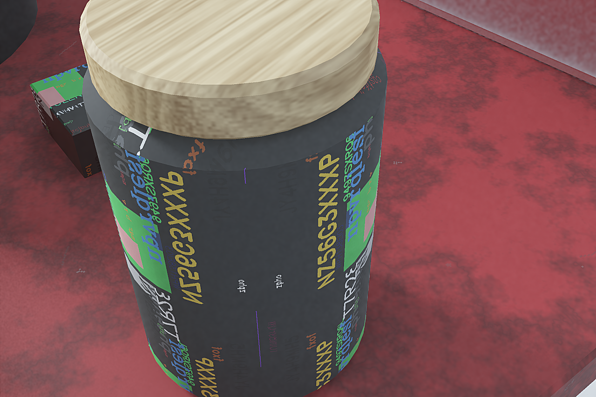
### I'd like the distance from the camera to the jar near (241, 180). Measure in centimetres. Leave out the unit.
16.5

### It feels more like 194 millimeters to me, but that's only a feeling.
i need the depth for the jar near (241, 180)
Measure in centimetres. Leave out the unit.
16.5

